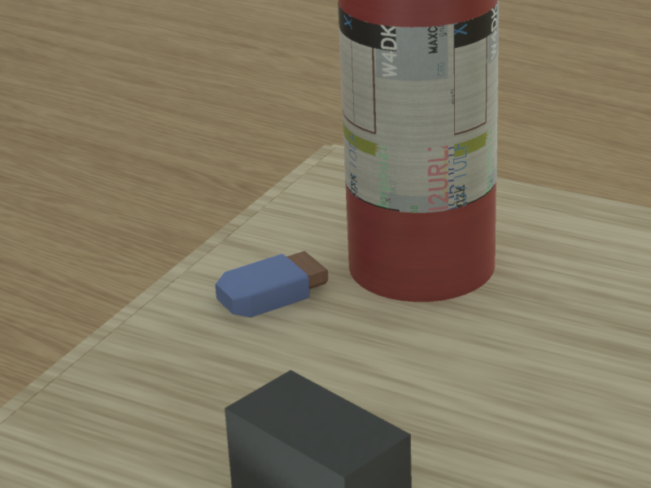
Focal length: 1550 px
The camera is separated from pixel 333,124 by 3420 mm.
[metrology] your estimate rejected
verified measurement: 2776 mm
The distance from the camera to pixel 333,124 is 2776 mm.
